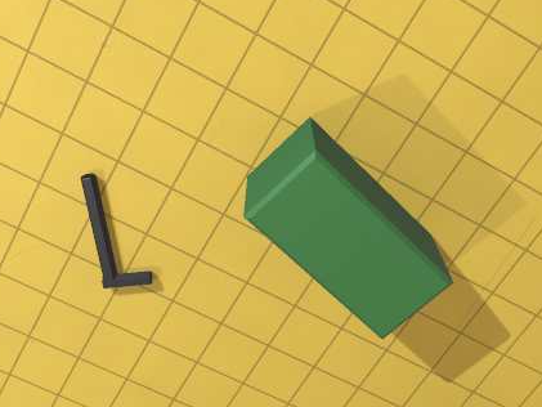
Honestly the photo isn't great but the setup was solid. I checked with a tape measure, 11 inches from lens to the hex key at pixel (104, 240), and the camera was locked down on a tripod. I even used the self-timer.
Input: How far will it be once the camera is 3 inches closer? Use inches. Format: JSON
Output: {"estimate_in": 8}
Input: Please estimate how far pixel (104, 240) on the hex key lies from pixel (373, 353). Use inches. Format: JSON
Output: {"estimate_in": 5}
